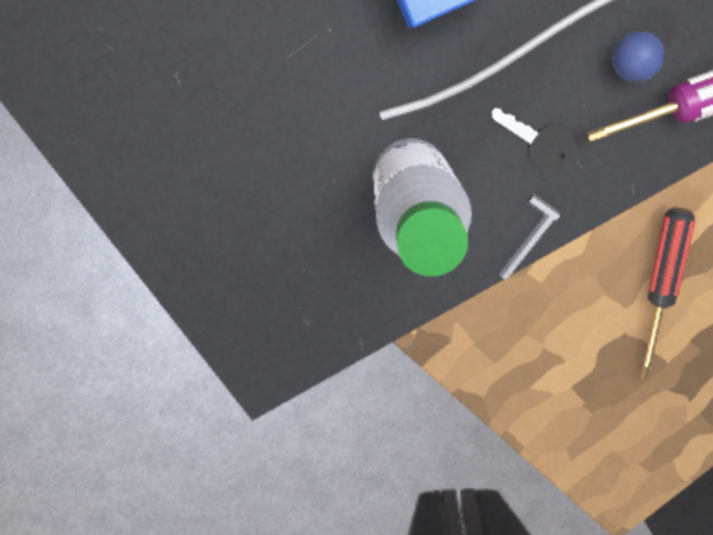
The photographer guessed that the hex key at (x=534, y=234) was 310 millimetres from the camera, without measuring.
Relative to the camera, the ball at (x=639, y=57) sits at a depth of 346 millimetres.
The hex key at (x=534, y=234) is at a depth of 404 millimetres.
